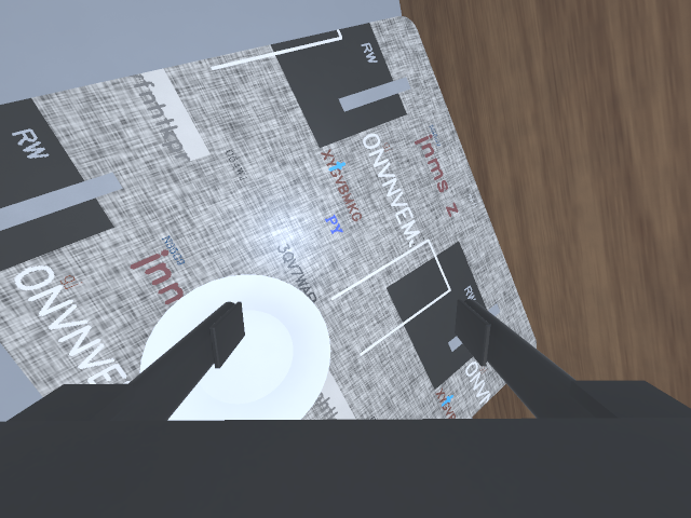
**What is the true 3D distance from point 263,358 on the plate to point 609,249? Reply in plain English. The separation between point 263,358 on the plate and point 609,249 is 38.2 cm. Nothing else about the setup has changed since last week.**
38.2 cm

